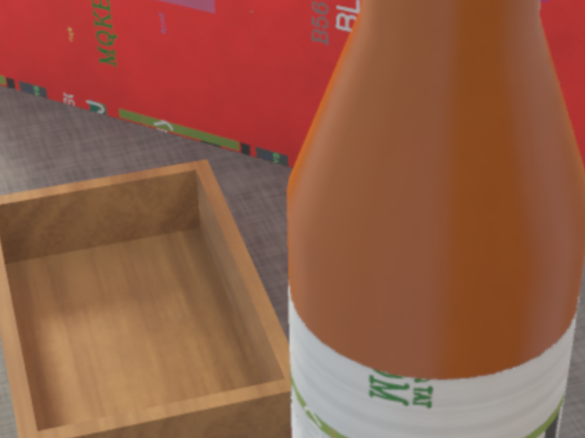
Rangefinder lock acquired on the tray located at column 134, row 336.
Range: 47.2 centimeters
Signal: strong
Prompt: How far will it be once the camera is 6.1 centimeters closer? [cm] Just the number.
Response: 41.1

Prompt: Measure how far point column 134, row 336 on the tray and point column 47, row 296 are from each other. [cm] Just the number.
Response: 4.2

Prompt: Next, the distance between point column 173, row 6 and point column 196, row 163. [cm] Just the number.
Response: 7.6

